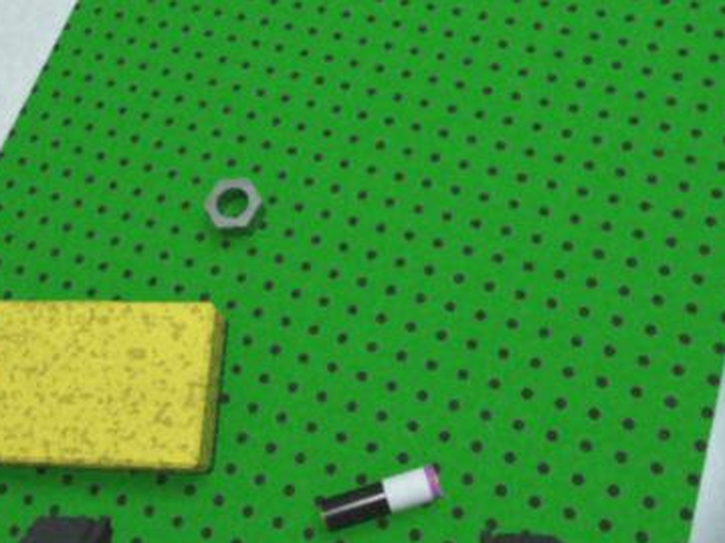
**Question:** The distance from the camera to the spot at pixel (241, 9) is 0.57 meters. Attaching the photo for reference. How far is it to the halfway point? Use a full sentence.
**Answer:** It works out to 0.285 meters.

